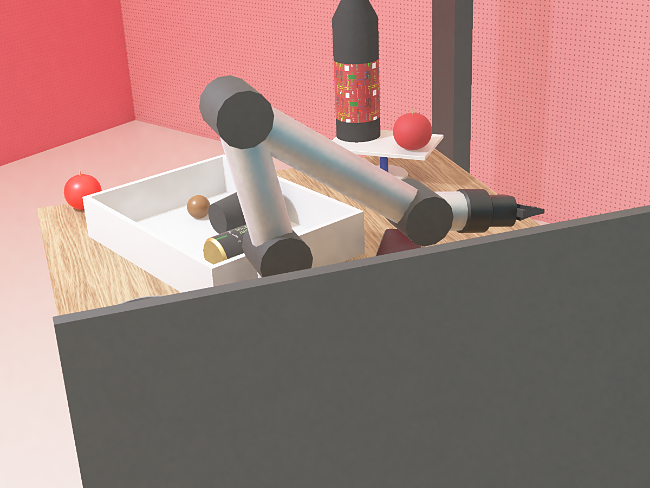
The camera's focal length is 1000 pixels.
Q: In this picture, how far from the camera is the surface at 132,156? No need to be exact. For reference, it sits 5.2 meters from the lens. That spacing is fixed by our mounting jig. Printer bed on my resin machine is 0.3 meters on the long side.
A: 5.2 meters, as you mentioned.
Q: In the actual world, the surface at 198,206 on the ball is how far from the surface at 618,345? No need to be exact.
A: 0.8 meters
